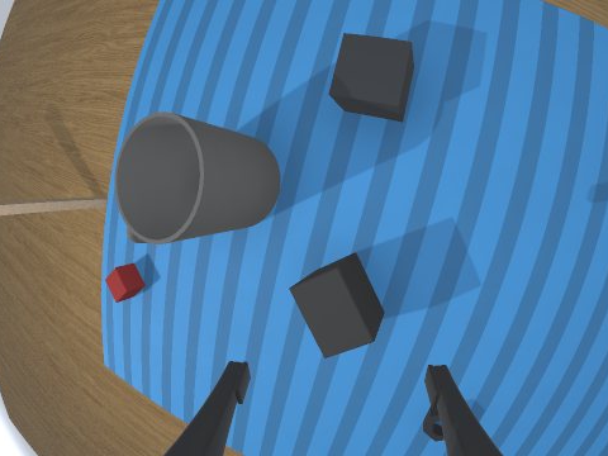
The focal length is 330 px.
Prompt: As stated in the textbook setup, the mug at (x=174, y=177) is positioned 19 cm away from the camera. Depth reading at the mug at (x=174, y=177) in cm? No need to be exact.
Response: 19 cm

